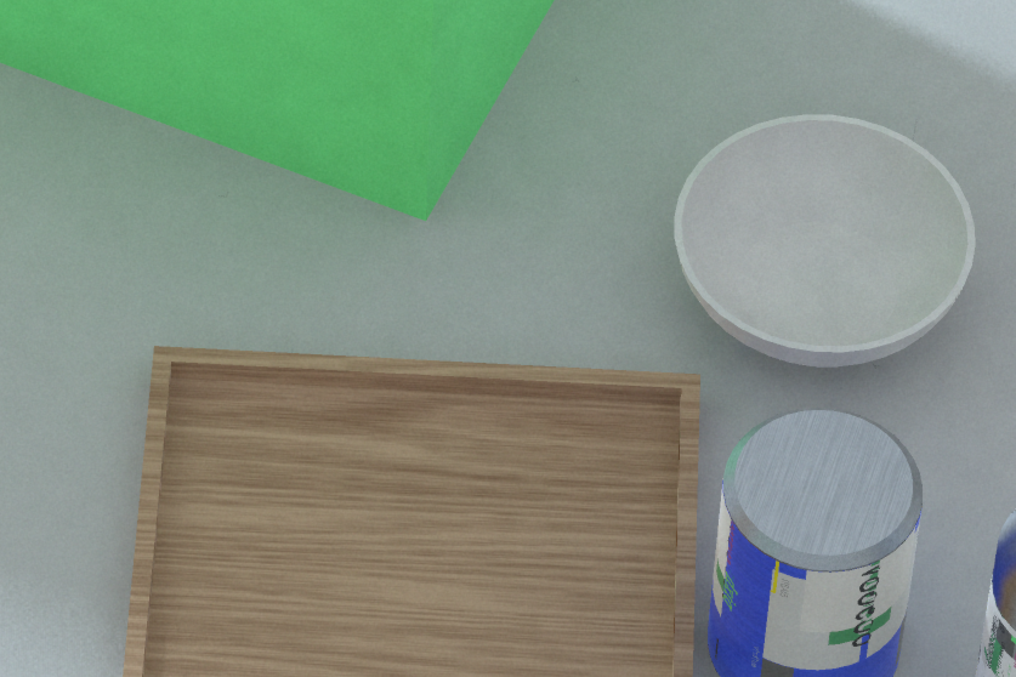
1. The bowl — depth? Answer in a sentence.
The bowl has a depth from the camera of 2.45 m.
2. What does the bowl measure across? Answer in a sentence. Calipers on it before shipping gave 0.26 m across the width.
Width-wise, the bowl comes in at 0.26 m.
